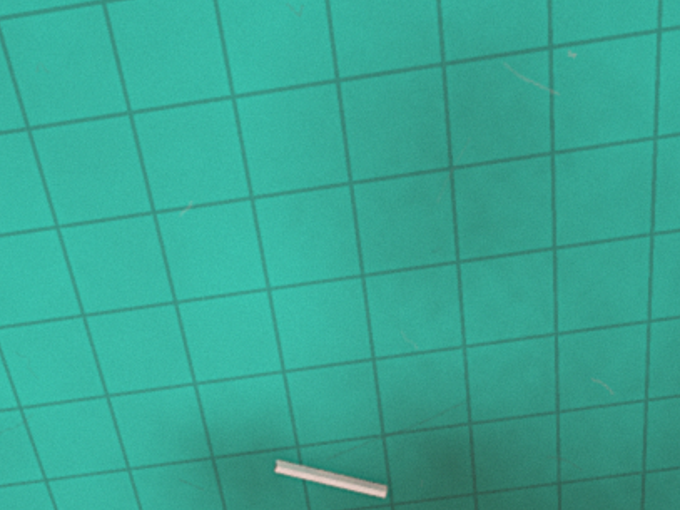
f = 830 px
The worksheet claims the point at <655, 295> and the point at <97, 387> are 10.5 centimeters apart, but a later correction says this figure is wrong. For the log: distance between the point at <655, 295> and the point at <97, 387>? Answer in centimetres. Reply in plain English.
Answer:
About 16.1 centimeters.
